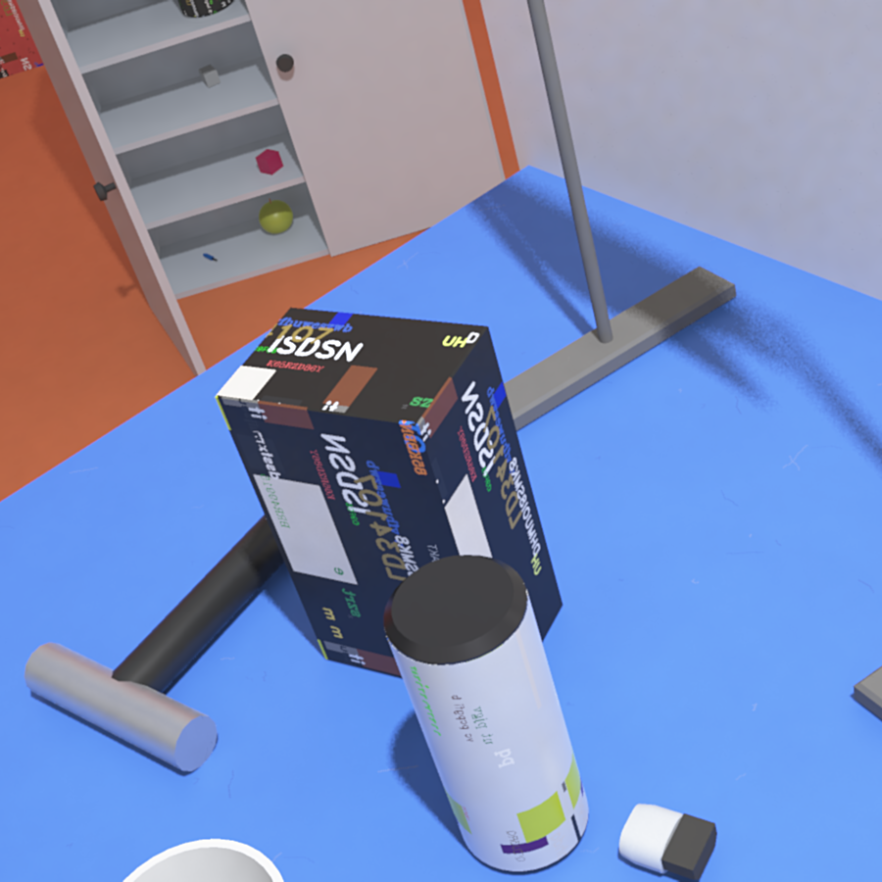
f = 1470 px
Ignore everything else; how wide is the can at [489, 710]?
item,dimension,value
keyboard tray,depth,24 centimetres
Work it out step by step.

Distance from the camera ≈ 54.5 cm
Endpoints: (423, 733), (555, 695)
Size in pixels = sqrt((555 - 423)^2 + (733 - 695)^2) = 137 px
Real size = distance from the camera * size in pixels / focal length = 54.5 * 137 / 1470 = 5.1 cm
